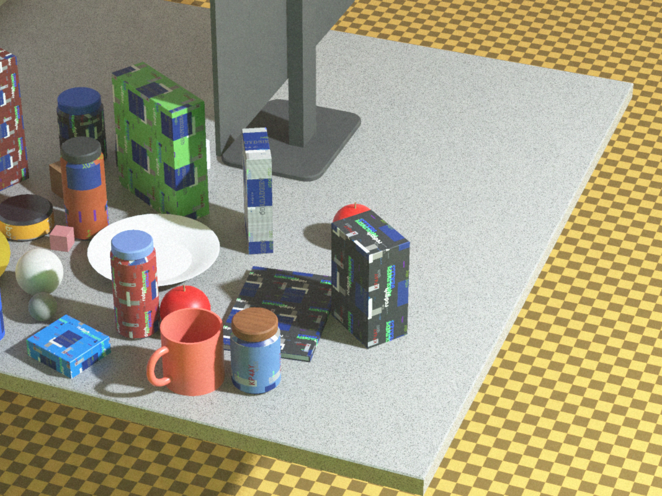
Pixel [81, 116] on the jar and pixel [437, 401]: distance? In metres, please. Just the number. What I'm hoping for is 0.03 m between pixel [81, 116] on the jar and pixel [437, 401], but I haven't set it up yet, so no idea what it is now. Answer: 0.79
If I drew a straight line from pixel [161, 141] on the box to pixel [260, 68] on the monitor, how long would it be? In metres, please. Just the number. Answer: 0.19
